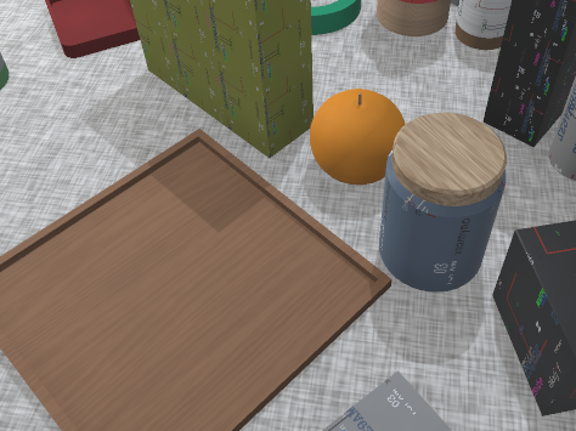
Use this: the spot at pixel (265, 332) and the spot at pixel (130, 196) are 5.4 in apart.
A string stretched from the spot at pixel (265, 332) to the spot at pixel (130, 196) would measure 5.4 in.
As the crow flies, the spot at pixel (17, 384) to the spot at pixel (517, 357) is 10.6 in.
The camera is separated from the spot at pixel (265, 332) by 14.9 in.
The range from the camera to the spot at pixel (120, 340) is 15 in.
